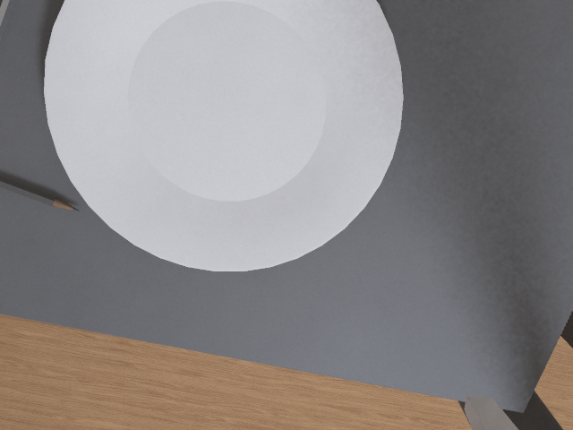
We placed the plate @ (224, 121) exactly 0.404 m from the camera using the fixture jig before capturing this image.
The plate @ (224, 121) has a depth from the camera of 0.404 m.
